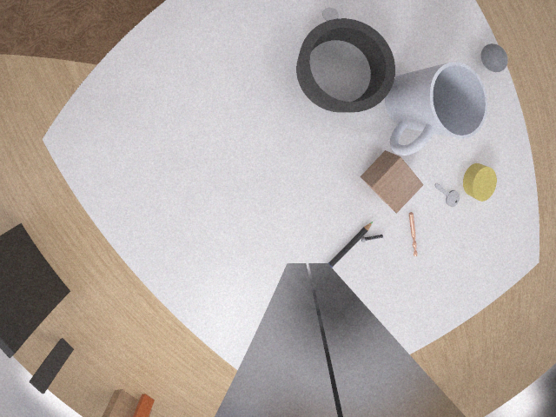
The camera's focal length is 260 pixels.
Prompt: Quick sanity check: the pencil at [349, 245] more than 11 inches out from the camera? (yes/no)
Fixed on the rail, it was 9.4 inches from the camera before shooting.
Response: No.

